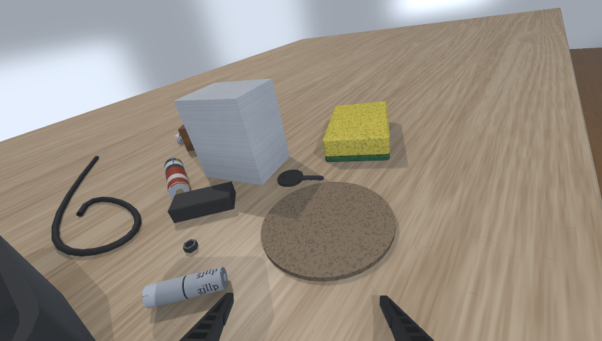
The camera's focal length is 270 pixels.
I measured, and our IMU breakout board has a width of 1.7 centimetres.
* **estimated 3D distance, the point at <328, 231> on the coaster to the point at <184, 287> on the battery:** 10 centimetres.
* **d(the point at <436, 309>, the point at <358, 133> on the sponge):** 17 centimetres.
